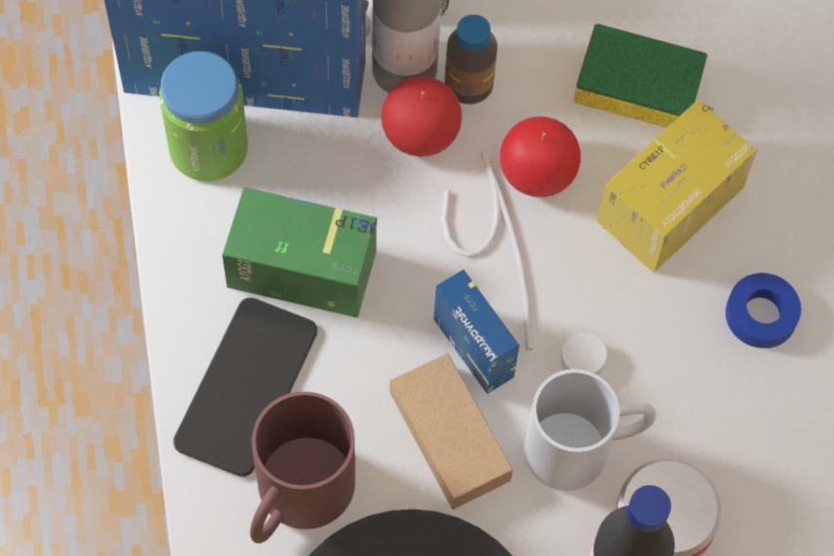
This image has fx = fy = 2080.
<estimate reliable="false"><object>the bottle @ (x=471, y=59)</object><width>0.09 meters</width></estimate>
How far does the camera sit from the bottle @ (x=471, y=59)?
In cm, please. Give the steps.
Physical size: about 4.4 cm
Endpoints: (446, 57), (496, 61)
Apparent size = sqrt((496 - 446)^2 + (61 - 57)^2) = 50 px
Distance from the camera = focal length * physical size / apparent size = 2080 * 4.4 / 50 = 183.0 cm
